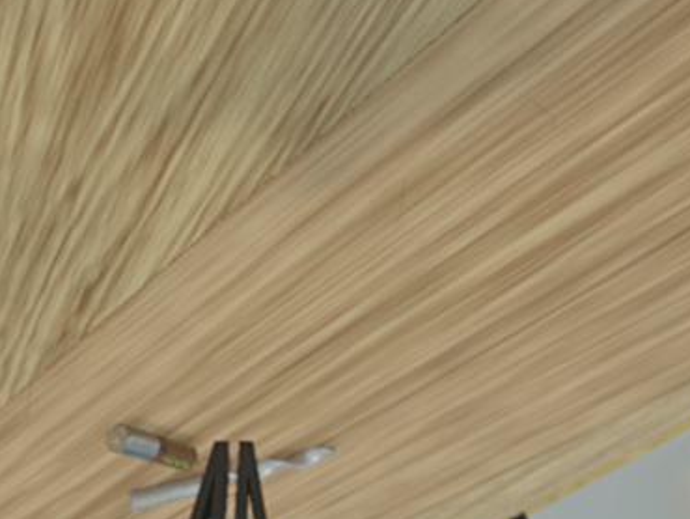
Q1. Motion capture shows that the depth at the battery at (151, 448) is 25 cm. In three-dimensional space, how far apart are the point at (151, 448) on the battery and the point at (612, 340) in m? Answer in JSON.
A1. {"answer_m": 0.216}

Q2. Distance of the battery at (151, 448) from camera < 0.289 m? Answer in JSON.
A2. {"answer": true}

